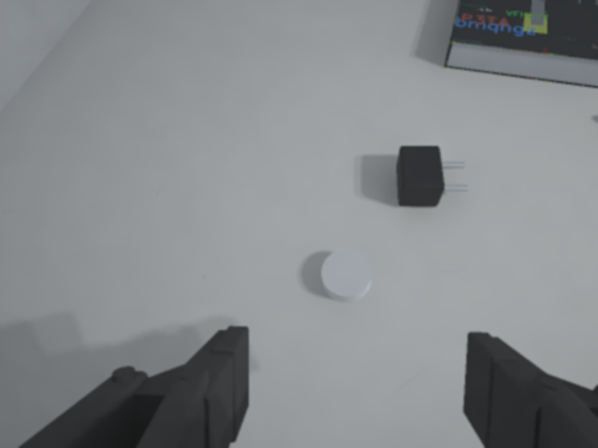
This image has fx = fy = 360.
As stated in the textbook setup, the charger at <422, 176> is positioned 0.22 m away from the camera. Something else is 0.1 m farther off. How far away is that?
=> 0.32 m
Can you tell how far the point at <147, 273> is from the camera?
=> 0.24 m
